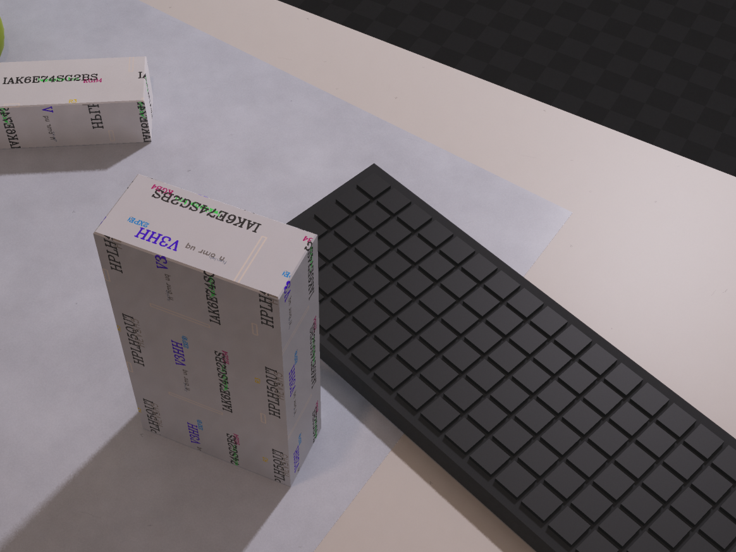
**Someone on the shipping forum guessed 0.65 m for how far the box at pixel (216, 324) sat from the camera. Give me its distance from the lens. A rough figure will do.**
0.54 m or so.

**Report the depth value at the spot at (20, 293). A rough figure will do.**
Somewhere near 0.72 m.

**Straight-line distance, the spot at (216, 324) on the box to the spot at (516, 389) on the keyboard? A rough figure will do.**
approx 0.2 m

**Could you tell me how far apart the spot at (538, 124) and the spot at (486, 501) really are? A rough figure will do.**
Somewhere around 0.31 m.

